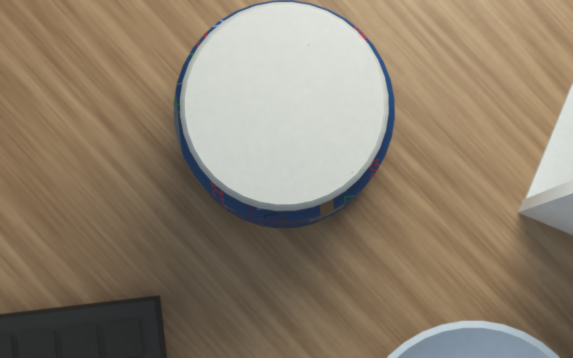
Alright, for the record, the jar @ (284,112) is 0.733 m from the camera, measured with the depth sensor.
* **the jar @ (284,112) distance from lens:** 0.733 m
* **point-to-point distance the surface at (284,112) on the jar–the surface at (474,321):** 0.146 m
